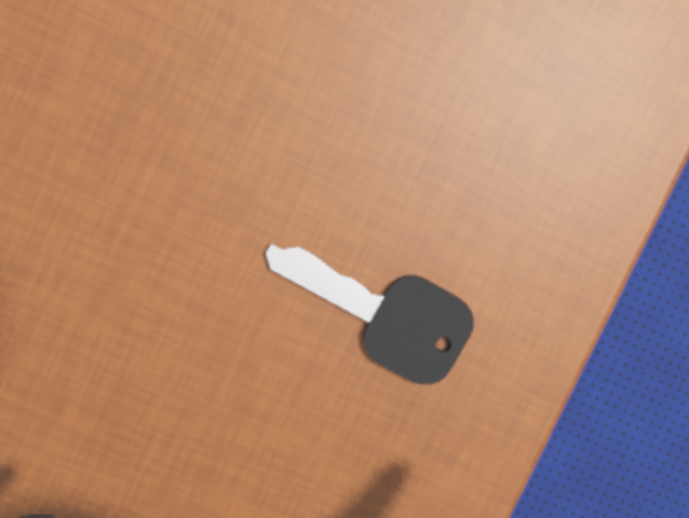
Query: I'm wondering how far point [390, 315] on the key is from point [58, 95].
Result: Close to 3.9 inches.
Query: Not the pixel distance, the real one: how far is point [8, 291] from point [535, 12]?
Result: Roughly 6 inches.
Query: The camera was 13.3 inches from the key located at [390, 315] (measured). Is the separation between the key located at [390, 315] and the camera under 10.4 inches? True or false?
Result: false
